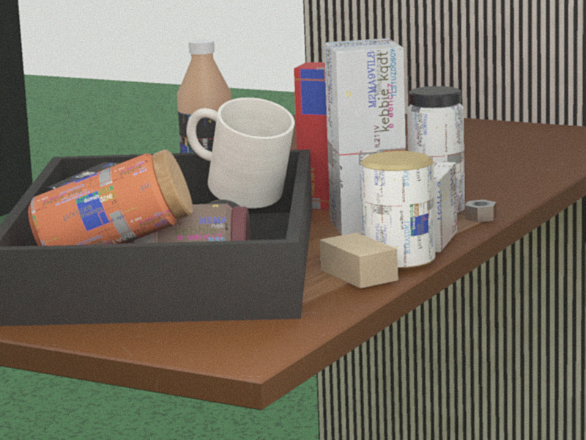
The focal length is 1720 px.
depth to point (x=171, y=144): 6.2 meters
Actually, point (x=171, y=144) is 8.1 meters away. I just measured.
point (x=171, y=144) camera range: 8.1 meters
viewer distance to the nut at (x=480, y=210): 2.5 meters
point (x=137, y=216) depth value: 2.2 meters
